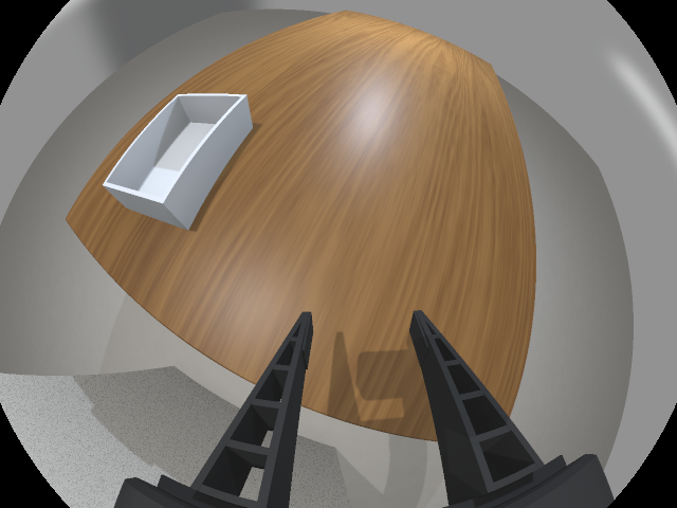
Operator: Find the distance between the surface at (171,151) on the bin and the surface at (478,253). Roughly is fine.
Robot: 42 cm.
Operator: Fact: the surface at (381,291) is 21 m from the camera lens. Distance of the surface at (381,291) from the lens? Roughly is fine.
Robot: 21 m can't be right. It looks like about 21 cm.
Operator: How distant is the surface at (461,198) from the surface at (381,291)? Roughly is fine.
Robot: 17 cm.
